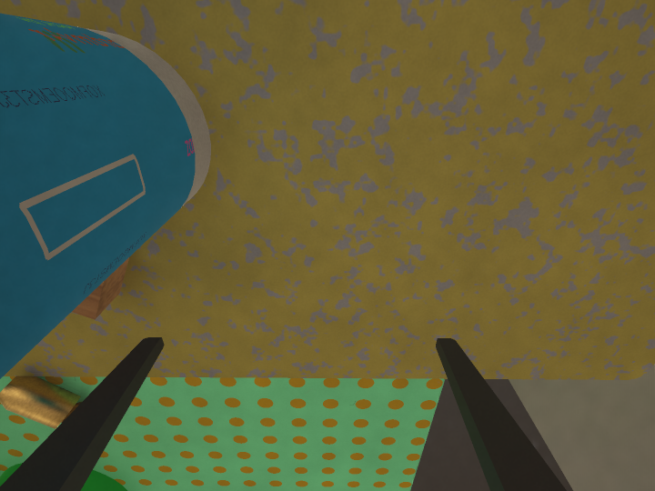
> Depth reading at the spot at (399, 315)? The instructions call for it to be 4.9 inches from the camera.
5.7 inches
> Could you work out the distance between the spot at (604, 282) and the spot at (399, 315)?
3.5 inches
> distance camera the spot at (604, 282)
5.4 inches
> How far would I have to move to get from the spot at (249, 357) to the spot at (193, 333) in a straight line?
1.2 inches
